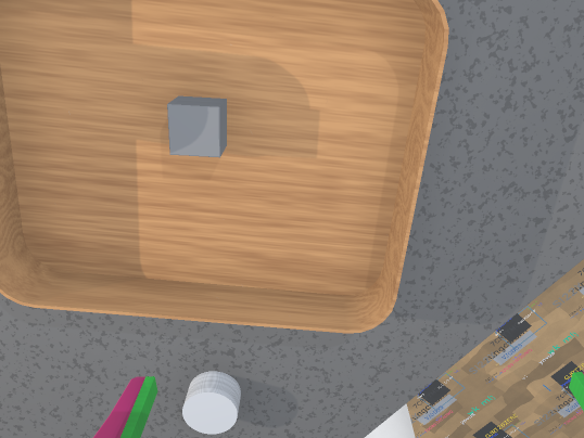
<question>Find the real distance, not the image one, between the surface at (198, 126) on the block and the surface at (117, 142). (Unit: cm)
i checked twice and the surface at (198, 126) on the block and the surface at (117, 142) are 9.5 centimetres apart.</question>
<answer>9.5 centimetres</answer>
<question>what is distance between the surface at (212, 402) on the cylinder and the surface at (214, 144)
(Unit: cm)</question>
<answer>28.5 centimetres</answer>
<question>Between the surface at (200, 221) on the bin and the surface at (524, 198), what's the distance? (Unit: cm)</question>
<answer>31.3 centimetres</answer>
